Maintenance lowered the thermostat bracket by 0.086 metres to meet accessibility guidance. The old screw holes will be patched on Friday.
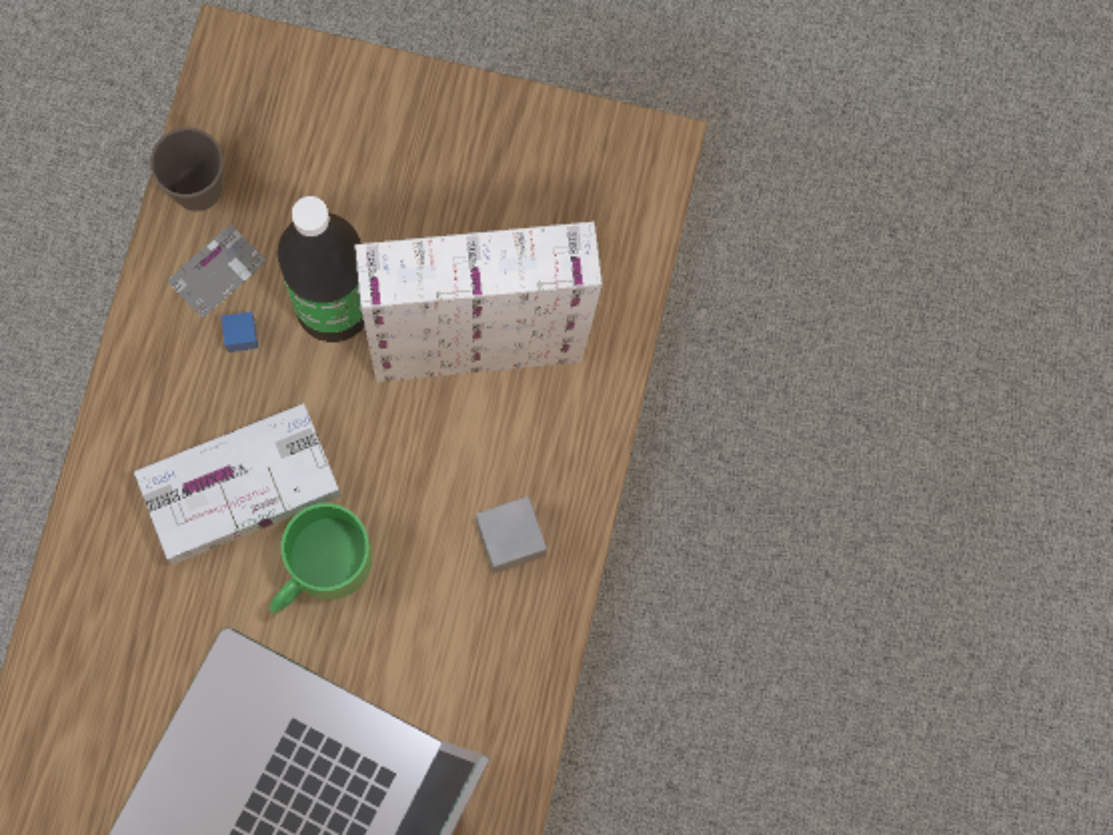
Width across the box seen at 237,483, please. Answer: approx. 0.09 metres
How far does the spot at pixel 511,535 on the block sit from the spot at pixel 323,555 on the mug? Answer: approx. 0.19 metres
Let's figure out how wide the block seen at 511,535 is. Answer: approx. 0.05 metres
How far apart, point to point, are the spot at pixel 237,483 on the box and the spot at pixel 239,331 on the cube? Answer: approx. 0.15 metres
